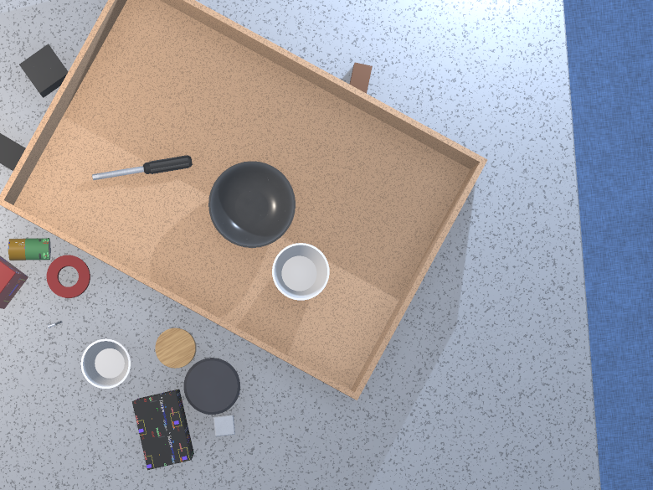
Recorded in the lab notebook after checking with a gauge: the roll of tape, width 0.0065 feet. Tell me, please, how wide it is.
That 0.0065 feet doesn't fit this picture. I'd estimate 0.2 feet.
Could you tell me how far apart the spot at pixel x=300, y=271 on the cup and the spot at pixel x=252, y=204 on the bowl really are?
0.4 feet
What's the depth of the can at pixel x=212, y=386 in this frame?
9.5 feet
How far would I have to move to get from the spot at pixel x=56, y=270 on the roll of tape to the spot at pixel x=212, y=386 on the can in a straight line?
1 foot
